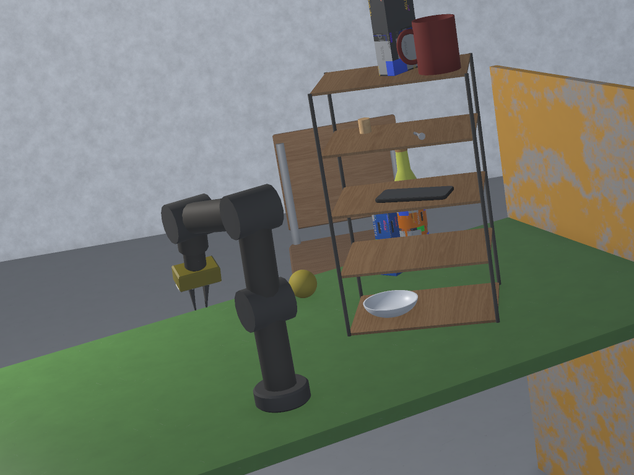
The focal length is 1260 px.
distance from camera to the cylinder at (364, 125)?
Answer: 2.69 m
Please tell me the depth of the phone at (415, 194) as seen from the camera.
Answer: 2.63 m
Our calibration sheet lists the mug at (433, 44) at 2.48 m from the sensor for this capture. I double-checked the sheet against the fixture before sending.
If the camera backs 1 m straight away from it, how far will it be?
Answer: 3.48 m
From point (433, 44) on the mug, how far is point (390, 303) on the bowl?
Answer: 0.61 m
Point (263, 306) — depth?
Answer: 2.3 m
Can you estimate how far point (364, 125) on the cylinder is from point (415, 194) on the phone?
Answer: 0.19 m
